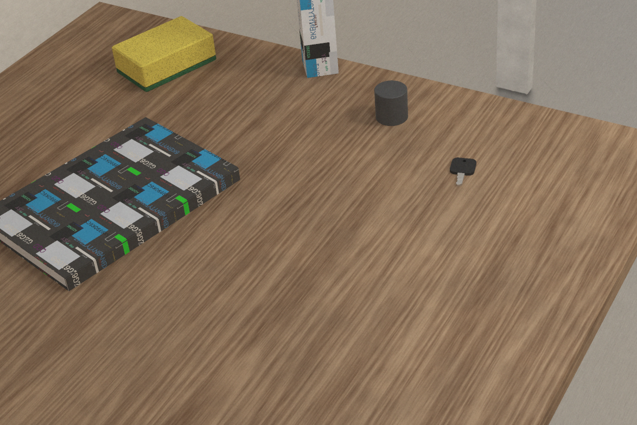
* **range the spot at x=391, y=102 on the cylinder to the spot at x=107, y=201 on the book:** 35 cm
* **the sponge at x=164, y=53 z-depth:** 146 cm
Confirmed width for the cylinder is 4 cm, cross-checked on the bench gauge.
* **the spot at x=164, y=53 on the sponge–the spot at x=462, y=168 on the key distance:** 45 cm
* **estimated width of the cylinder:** 4 cm
